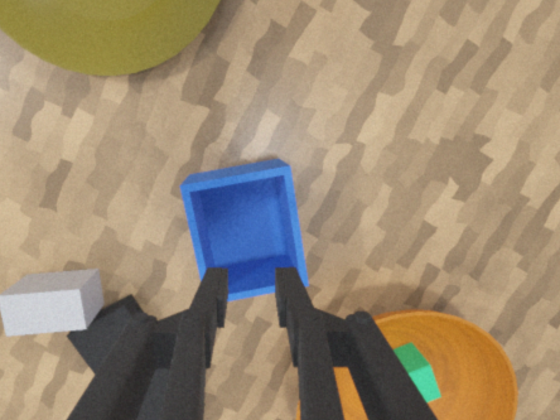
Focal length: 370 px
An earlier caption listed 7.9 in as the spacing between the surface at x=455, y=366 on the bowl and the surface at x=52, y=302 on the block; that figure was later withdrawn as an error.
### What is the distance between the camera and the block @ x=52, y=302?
The camera is separated from the block @ x=52, y=302 by 10.6 in.

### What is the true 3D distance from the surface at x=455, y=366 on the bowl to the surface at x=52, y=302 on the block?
A string stretched from the surface at x=455, y=366 on the bowl to the surface at x=52, y=302 on the block would measure 14.2 in.

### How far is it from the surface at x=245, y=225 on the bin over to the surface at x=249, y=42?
Measured in 3D, the distance from the surface at x=245, y=225 on the bin to the surface at x=249, y=42 is 5.9 in.

